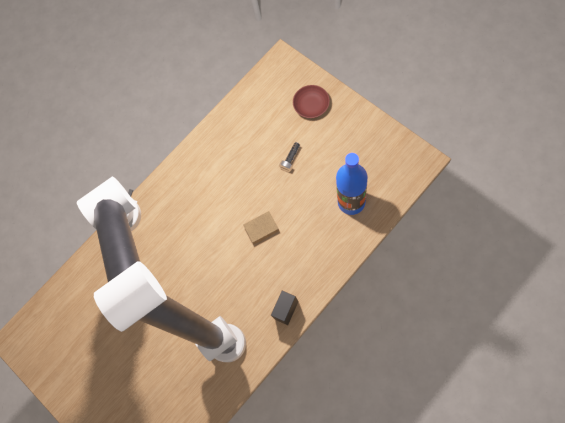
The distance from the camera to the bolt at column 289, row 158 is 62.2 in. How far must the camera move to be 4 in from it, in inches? 58.2 in
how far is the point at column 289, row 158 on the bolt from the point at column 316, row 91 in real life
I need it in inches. 9 in
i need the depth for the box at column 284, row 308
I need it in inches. 54.9 in
